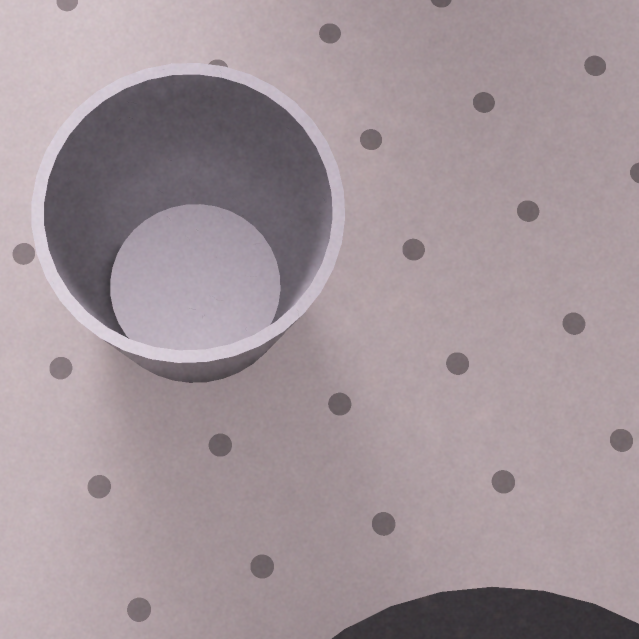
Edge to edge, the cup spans 7.5 cm.
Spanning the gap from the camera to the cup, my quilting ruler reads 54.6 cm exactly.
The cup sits 54.6 cm from the camera.
